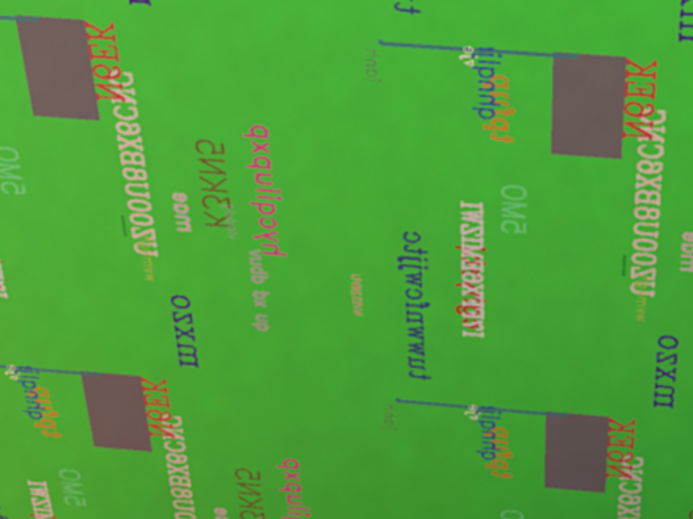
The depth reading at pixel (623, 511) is 19in.
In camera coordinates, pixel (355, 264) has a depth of 17.5in.
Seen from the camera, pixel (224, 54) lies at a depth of 16.2in.
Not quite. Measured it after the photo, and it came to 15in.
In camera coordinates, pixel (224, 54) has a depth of 15in.
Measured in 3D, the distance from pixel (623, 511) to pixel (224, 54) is 4.9in.
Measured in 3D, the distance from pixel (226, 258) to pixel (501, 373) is 2.1in.
